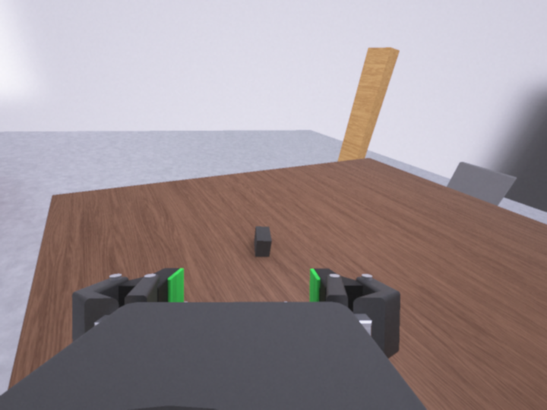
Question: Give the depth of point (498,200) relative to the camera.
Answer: About 1.644m from the camera.

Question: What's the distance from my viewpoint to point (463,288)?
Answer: Point (463,288) sits about 0.379m away.

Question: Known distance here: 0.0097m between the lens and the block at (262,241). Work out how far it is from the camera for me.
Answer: I think there's been a mix-up: it looks like 0.37m, not 0.0097m.

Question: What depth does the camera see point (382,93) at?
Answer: It's 1.934m away.

